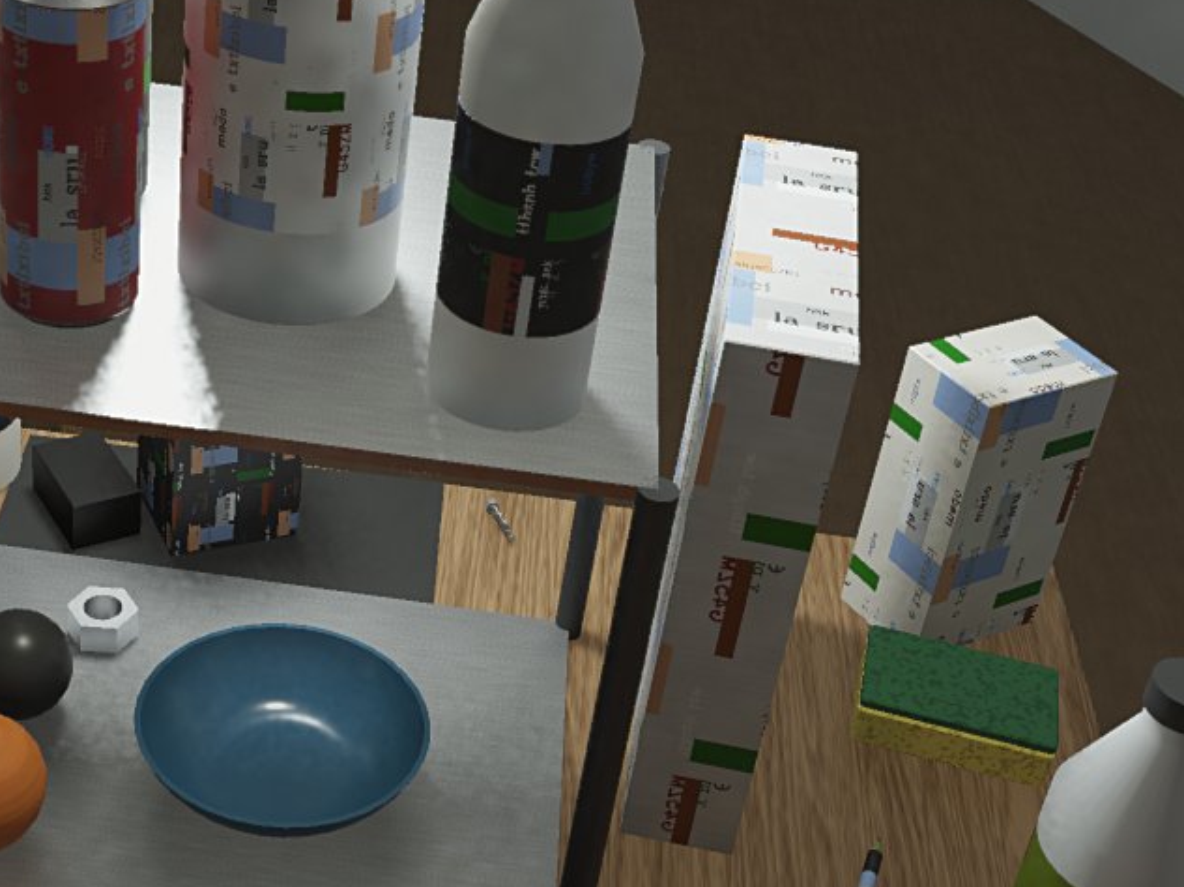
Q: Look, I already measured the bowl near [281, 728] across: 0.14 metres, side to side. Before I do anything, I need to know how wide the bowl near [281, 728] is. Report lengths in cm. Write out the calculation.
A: True size ≈ 14.0 cm (your figure)
There's nothing to calculate: the width is 14.0 cm.
